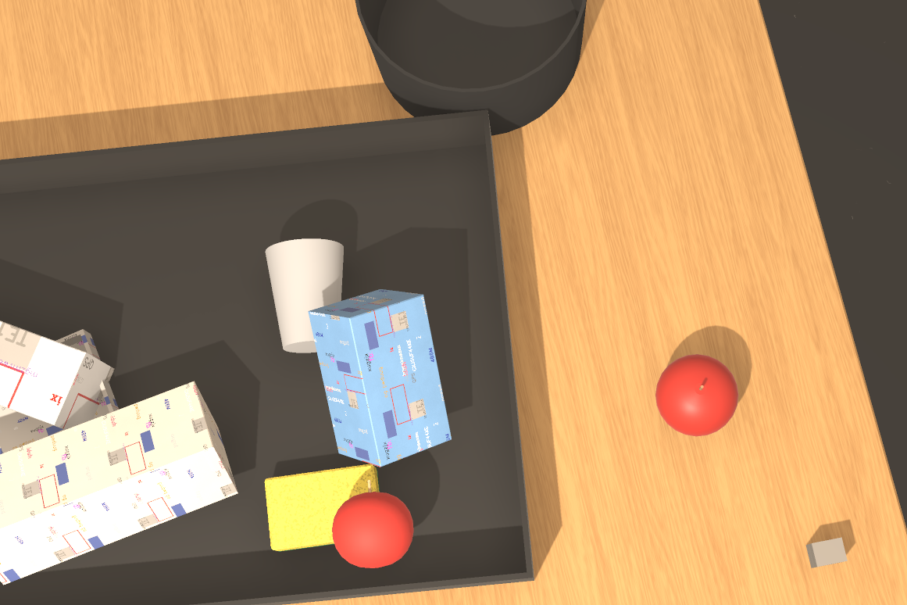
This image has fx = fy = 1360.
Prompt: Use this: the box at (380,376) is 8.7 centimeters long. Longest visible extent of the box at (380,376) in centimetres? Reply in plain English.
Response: It's 8.7 centimeters long.

